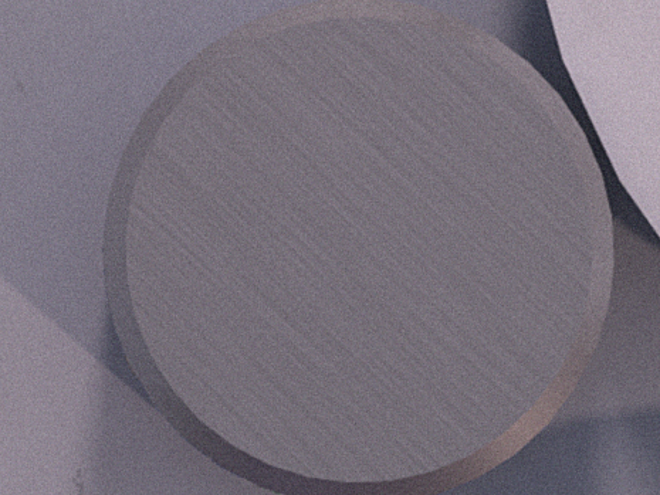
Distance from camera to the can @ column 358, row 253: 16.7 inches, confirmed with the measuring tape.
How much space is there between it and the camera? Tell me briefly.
It's 16.7 inches away.
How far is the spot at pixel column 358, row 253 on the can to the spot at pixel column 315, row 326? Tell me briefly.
It comes to 0.6 inches.
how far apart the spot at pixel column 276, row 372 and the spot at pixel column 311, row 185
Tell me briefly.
1.2 inches
